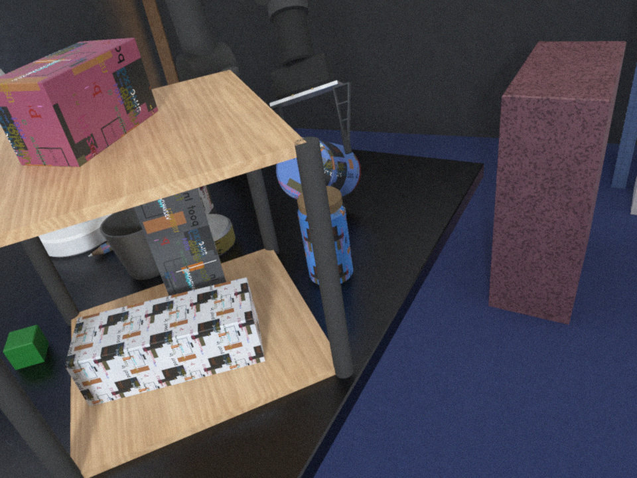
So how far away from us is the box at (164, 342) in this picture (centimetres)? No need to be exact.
54

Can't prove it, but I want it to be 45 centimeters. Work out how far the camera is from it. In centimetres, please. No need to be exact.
54

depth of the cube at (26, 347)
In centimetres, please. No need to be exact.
64

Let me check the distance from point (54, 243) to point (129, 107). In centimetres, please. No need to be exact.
44

